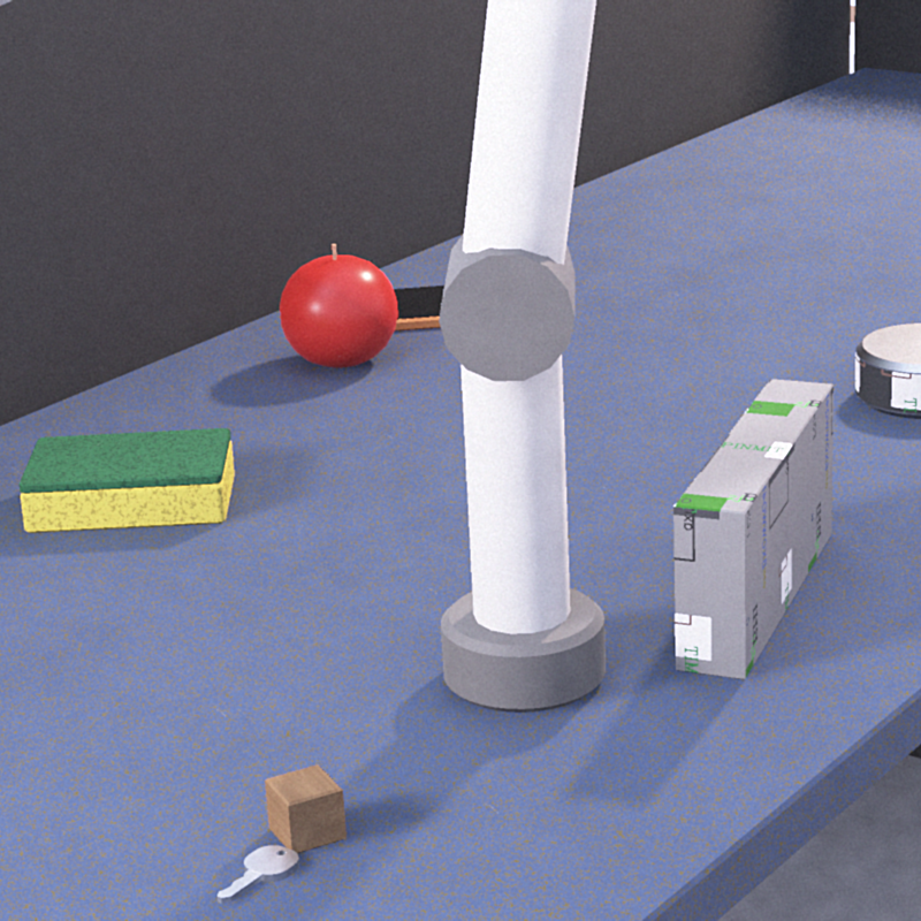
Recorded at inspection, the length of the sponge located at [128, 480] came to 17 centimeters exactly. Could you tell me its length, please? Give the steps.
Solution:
Real size ≈ 17.0 cm (given)
There's nothing to calculate: the length is 17.0 cm.
